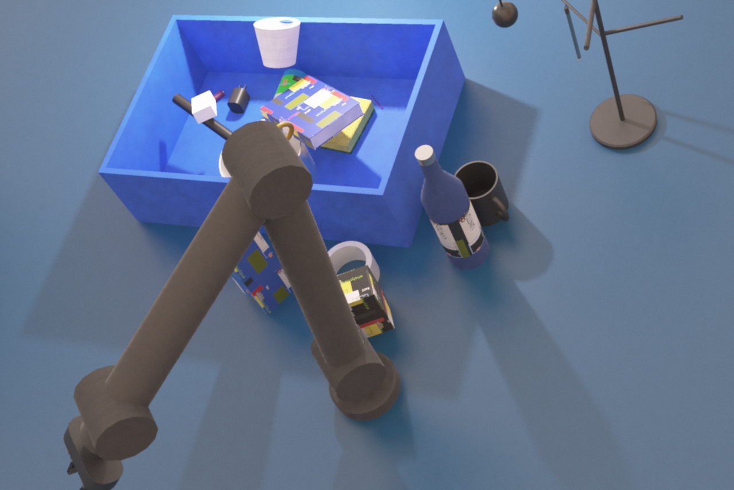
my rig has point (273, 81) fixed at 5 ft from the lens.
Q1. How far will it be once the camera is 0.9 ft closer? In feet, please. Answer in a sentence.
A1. That comes to 4.1 ft.

